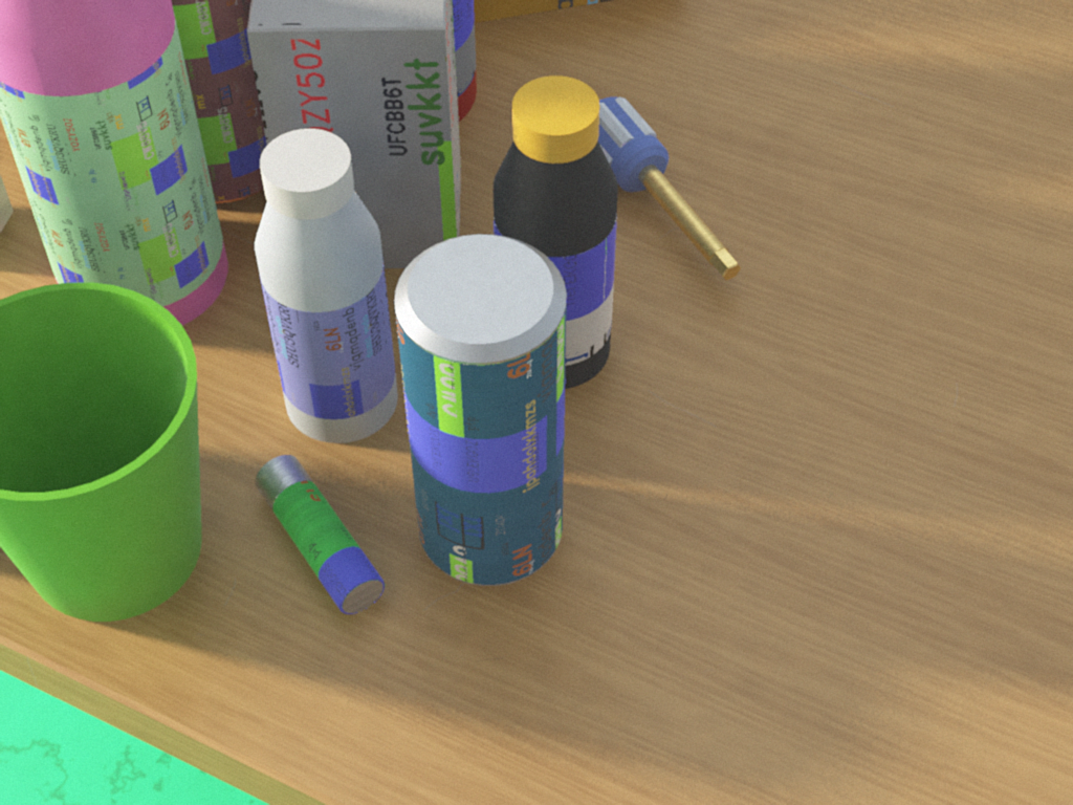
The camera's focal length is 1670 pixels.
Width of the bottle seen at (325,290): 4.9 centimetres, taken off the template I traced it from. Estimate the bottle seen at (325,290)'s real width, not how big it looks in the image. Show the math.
Actual size = 4.9 cm (your figure)
Answer: 4.9 cm
